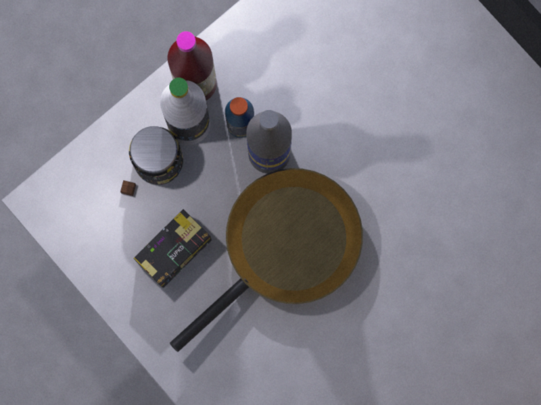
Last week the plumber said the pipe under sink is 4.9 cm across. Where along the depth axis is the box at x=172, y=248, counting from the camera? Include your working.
Actual size ~ 7.3 cm
Endpoints: (158, 233), (187, 263)
Size in the image = sqrt((187 - 158)**2 + (263 - 233)**2) = 42 px
Focal length ~ 1450 px
Depth = focal length * actual size / size in the image = 1450 * 7.3 / 42 = 252.0 cm
